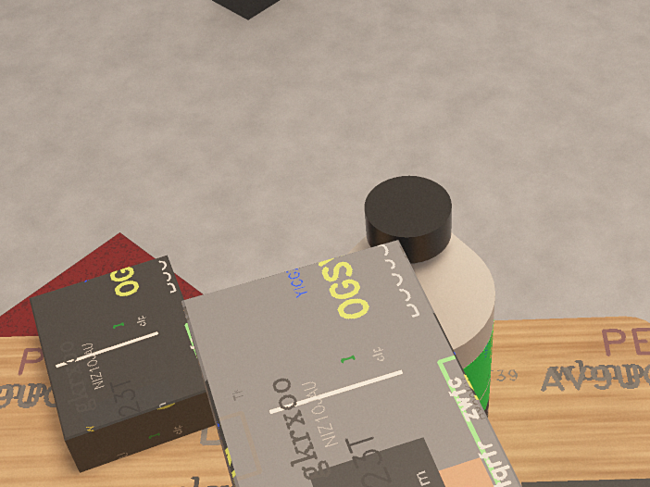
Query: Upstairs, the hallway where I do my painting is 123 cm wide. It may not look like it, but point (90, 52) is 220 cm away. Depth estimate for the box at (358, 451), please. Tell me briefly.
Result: It's 30.3 cm away.
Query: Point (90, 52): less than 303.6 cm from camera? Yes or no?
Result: yes
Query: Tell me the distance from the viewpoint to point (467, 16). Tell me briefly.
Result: 219.2 cm.
